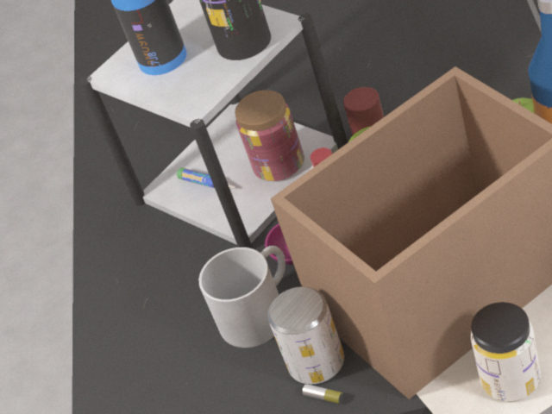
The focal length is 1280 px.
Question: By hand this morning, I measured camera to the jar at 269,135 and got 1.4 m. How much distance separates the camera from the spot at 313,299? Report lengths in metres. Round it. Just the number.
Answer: 1.2

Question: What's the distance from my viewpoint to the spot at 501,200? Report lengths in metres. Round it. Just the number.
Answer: 1.1

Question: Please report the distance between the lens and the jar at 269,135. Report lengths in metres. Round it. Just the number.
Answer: 1.4

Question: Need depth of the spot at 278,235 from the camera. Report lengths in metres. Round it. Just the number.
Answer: 1.4

